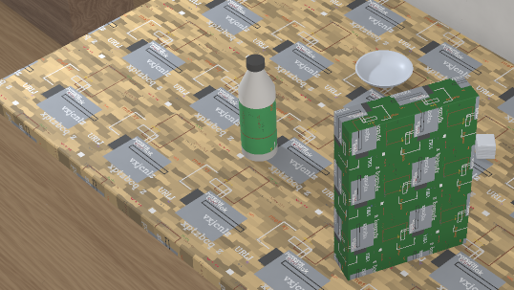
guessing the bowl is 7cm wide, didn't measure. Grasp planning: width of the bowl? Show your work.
Distance from the camera ~ 250.4 cm
Edge pixels: (355, 68), (412, 68)
Apparent size = 412 - 355 = 57 px
Focal length ~ 1410 px
Physical size = distance from the camera * apparent size / focal length = 250.4 * 57 / 1410 = 10.1 cm
